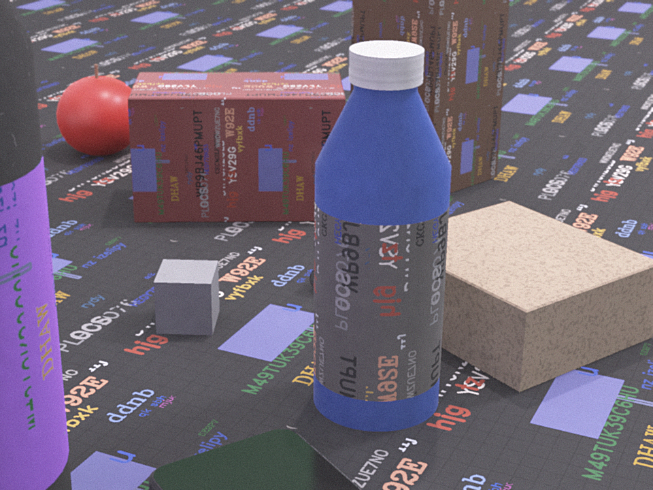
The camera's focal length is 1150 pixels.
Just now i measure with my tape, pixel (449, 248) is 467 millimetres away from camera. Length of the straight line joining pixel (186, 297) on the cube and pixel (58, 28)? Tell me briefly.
600 millimetres
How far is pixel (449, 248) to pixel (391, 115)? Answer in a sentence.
It comes to 111 millimetres.
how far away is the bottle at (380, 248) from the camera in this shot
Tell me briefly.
375 millimetres from the camera.
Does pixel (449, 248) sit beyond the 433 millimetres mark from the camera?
Yes
